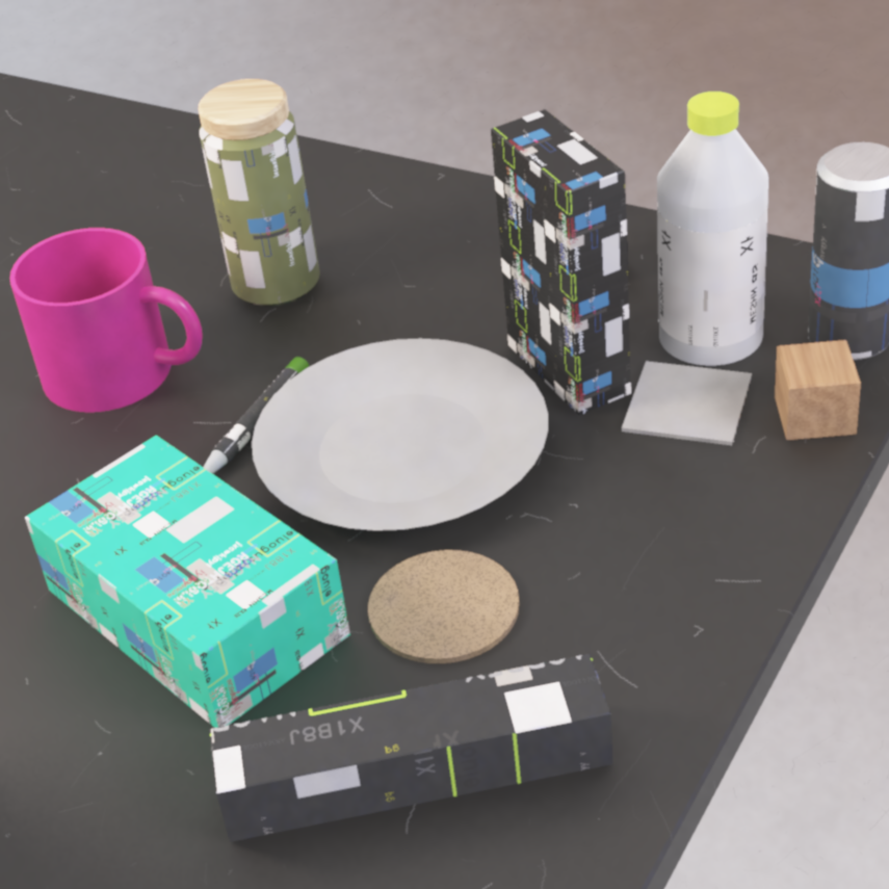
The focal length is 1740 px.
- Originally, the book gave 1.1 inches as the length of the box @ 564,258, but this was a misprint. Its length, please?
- 7.3 inches
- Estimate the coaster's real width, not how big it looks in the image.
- 3.3 inches
